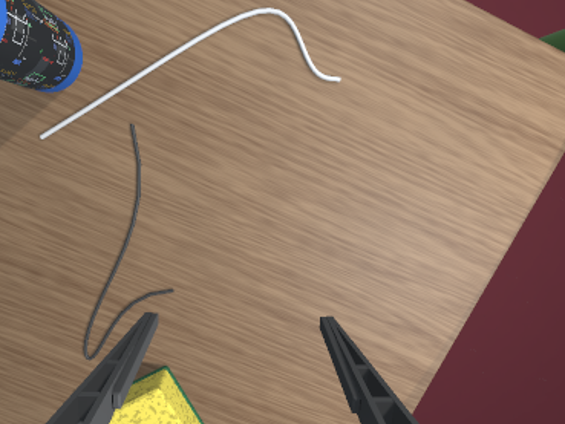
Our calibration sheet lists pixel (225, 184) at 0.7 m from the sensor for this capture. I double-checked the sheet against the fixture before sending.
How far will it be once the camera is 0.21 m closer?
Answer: 0.49 m
